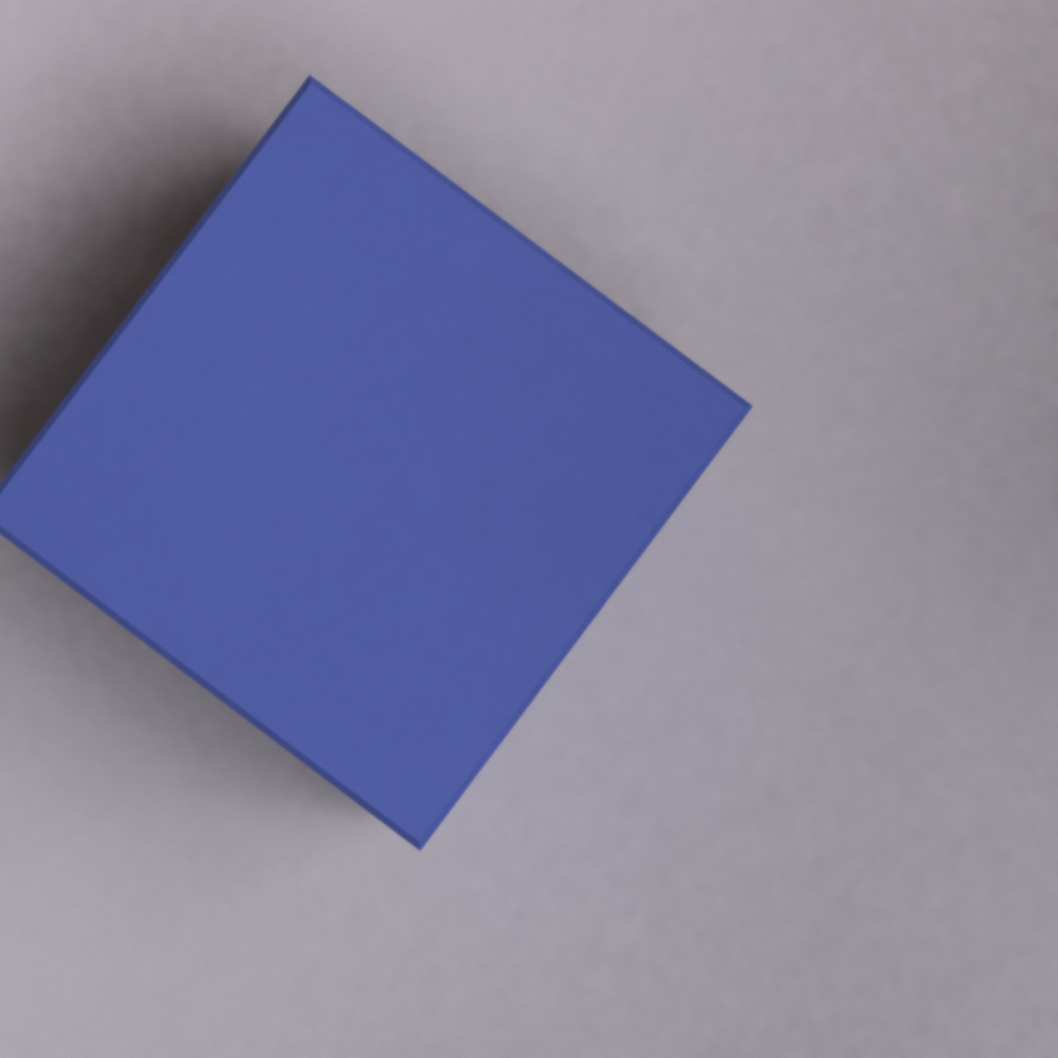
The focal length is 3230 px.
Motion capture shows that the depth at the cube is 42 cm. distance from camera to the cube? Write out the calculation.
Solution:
Distance ≈ 42.0 cm (from the question)
No estimate is needed, so the answer is 42.0 cm.
